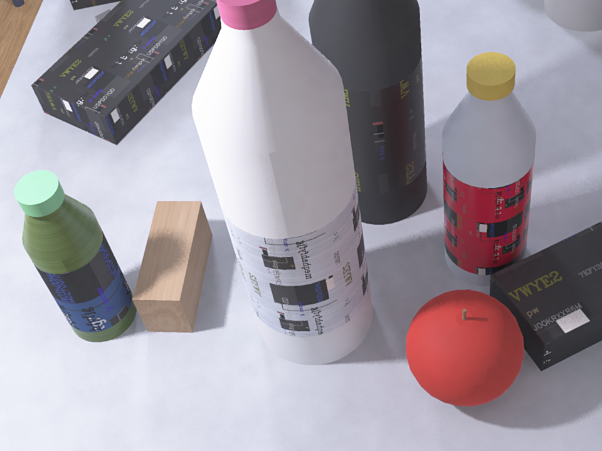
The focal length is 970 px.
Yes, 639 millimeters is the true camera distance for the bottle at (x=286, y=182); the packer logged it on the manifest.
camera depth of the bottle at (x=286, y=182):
639 millimeters
